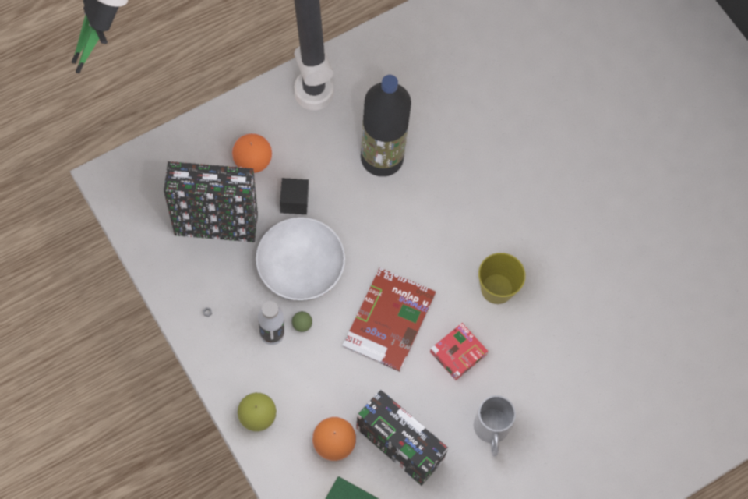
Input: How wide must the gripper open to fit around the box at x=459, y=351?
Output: I'd say 0.08 m.
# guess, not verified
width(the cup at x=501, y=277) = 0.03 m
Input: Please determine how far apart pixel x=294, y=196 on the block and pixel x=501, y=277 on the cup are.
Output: 0.43 m or so.
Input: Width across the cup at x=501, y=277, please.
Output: Around 0.09 m, I'd say.
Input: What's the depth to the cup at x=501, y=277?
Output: Looks like 2.7 m.
